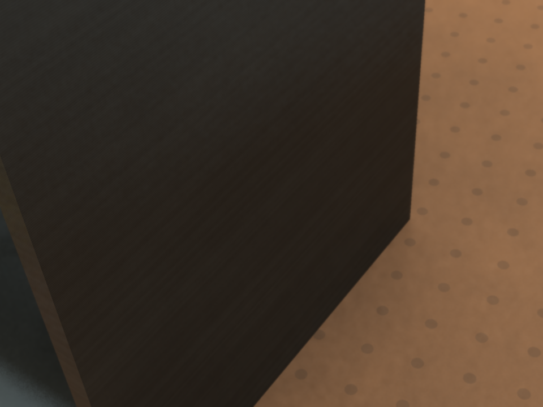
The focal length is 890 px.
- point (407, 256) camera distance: 38 cm.
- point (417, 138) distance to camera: 44 cm.
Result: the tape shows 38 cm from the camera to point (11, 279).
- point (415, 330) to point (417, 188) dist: 8 cm.
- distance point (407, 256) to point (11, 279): 17 cm.
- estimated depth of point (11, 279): 38 cm.
